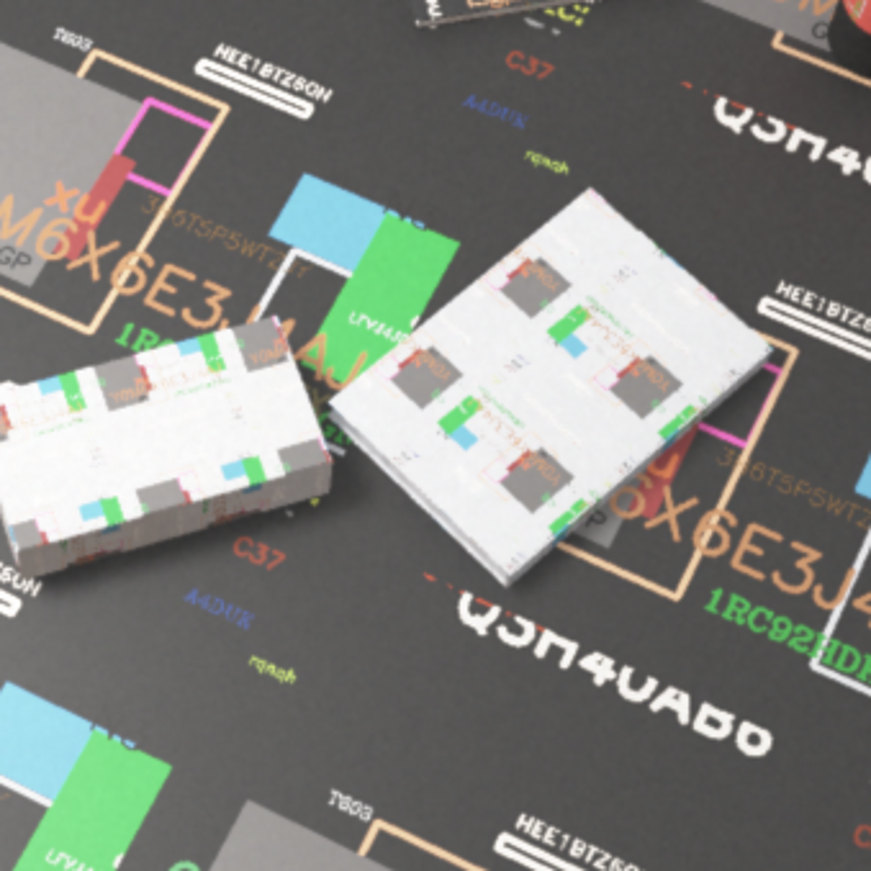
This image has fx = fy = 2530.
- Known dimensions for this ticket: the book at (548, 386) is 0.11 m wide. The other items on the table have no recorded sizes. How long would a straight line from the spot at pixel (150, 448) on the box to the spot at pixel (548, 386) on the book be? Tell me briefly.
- It comes to 0.17 m.
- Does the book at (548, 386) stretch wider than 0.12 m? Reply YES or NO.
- NO
